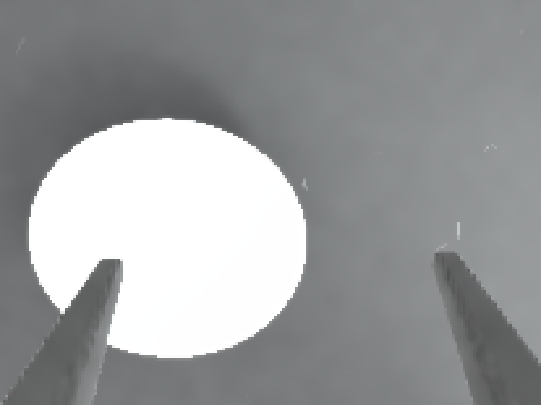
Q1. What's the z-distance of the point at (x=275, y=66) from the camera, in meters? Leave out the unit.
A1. 0.291

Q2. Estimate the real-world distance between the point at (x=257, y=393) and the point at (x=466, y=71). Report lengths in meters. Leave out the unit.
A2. 0.214

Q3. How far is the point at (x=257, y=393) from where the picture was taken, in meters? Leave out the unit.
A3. 0.388

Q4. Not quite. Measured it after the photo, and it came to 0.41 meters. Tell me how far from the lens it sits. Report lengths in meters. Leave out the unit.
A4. 0.41

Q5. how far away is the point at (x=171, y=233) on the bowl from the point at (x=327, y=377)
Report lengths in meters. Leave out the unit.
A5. 0.135

